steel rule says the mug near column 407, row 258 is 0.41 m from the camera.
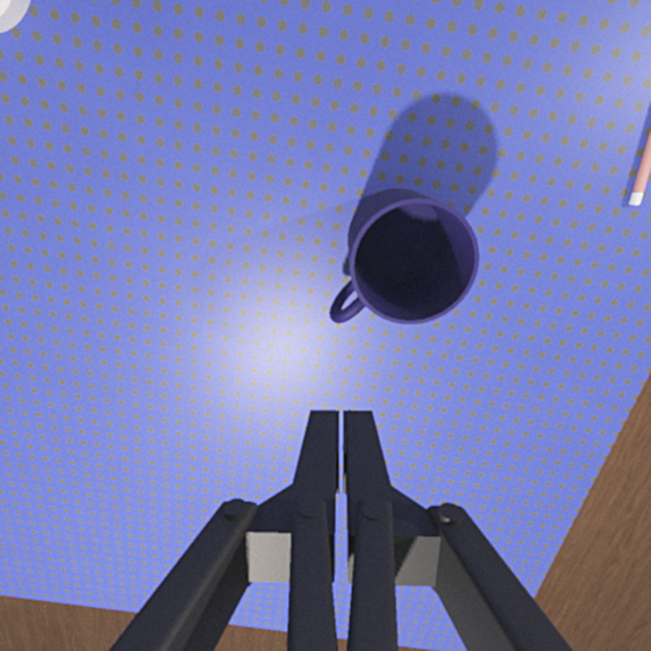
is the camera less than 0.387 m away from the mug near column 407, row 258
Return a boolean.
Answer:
false
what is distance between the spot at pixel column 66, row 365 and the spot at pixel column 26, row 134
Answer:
0.25 m
